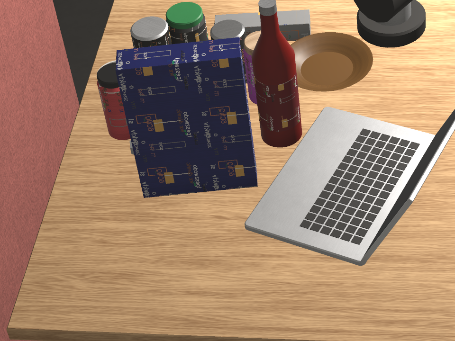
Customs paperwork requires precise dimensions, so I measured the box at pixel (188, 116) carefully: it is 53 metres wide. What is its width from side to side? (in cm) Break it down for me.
53 metres can't be right, so I'll go by the picture.
Depth ≈ 214.8 cm
Edge pixels: (128, 126), (248, 110)
Size in pixels = √((248 - 128)² + (126 - 110)²) = 121 px
Focal length ≈ 1280 px
Physical size = depth × size in pixels / focal length = 214.8 × 121 / 1280 = 20.3 cm
